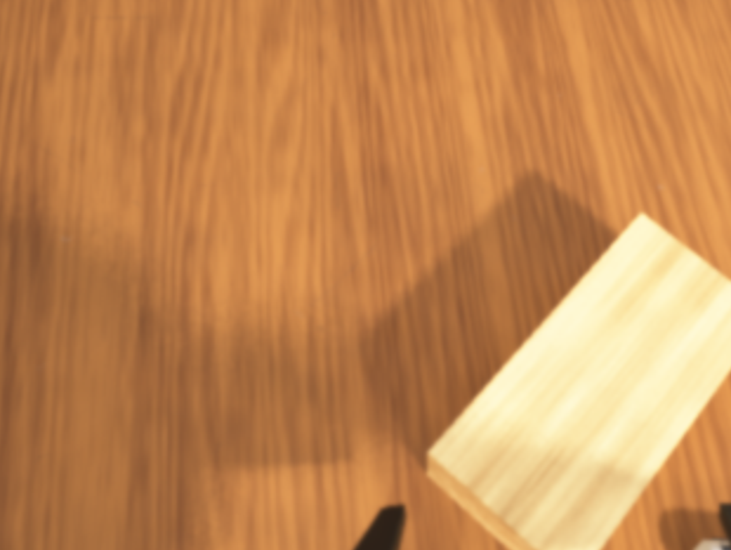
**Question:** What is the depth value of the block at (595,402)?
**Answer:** 14.6 cm

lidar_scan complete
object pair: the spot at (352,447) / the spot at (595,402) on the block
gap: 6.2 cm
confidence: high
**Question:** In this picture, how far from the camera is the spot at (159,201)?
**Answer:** 20.9 cm

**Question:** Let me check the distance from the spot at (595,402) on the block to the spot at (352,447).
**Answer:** 6.2 cm

